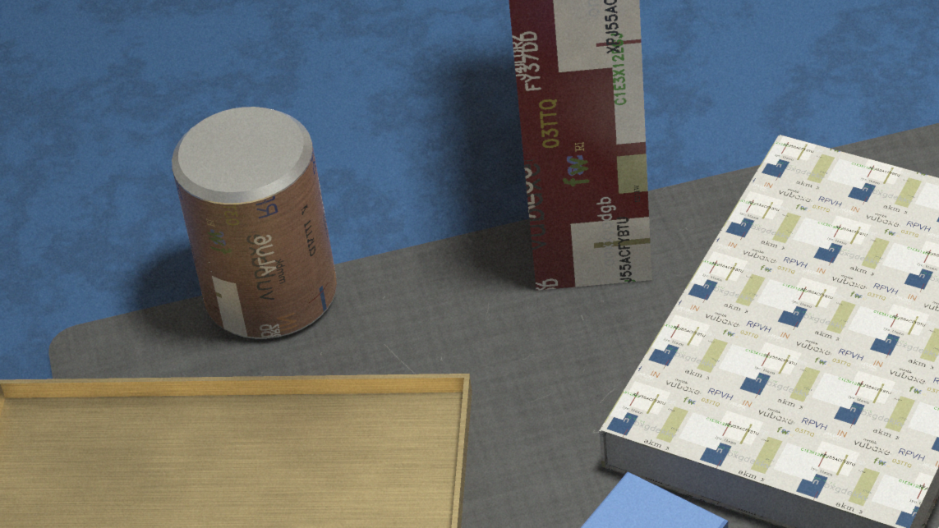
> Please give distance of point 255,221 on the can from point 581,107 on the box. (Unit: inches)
Estimated: 7 inches.
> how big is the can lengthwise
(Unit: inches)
That's around 5 inches.
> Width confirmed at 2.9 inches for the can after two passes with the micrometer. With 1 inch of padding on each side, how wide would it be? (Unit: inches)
It works out to 4.9 inches.
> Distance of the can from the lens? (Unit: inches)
The depth is 48.2 inches.
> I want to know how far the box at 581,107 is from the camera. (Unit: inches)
47.7 inches from the camera.
